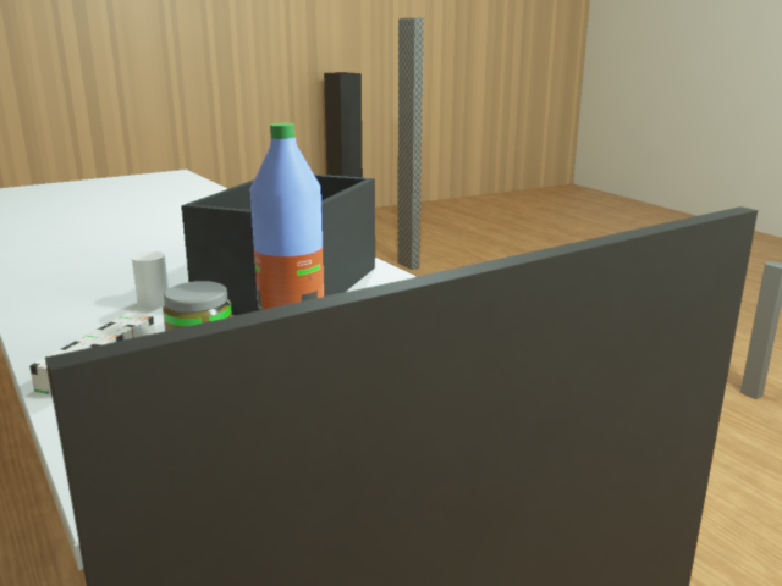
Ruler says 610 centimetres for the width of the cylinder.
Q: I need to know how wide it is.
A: Roughly 5.1 centimetres. The 610 centimetres figure must have the wrong number or unit.
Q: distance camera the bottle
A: 87.1 centimetres
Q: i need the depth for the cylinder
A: 112.4 centimetres
